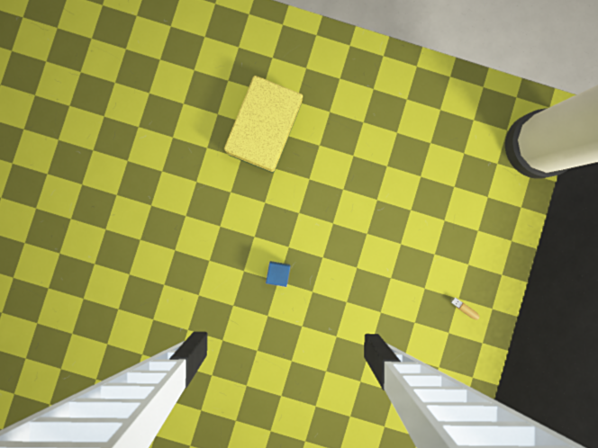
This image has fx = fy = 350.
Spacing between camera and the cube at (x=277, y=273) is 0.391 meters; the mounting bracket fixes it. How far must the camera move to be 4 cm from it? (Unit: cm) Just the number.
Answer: 35.1
